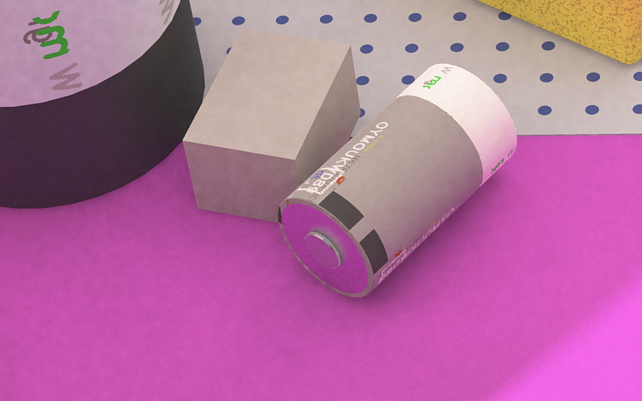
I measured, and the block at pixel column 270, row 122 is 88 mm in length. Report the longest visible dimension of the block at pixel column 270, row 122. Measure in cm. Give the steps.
Real size: about 8.8 cm (from the question)
There's nothing to calculate: the length is 8.8 cm.
